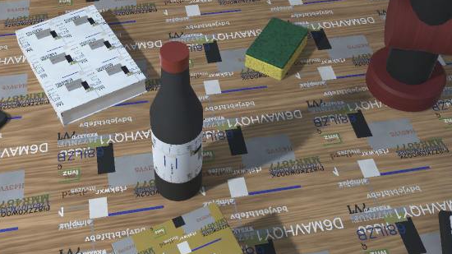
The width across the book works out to 0.133m.
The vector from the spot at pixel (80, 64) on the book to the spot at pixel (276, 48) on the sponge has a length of 0.289m.
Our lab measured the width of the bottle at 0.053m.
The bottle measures 0.053m across.
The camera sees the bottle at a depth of 0.621m.
